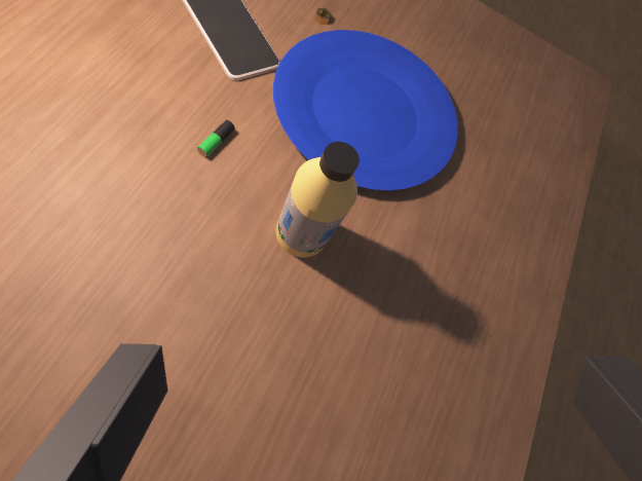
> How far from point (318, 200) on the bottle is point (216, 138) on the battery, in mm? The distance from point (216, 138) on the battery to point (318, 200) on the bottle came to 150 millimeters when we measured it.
150 millimeters
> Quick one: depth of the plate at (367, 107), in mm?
476 millimeters
